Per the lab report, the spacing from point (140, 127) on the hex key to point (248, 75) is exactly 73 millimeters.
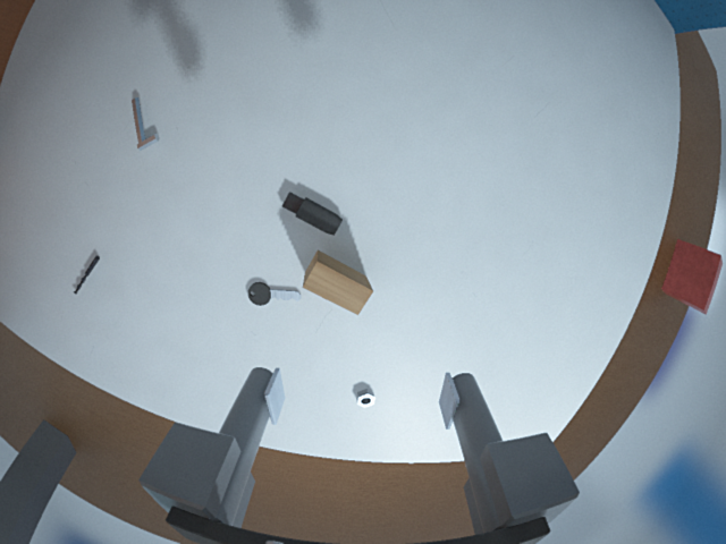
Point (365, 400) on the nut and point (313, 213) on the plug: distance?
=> 142 millimeters
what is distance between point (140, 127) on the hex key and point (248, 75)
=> 73 millimeters
